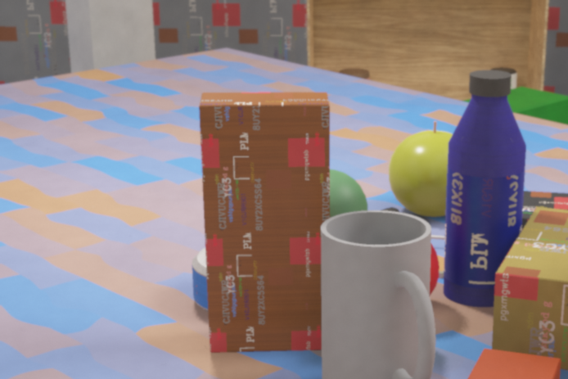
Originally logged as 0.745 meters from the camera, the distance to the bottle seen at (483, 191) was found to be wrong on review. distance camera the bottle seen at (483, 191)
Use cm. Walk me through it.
True size ≈ 17.3 cm
Opposite edges: (480, 306), (490, 70)
Size in pixels = sqrt((490 - 480)^2 + (306 - 70)^2) = 236 px
Focal length ≈ 1220 px
Distance from the camera = focal length * true size / size in pixels = 1220 * 17.3 / 236 = 89.4 cm
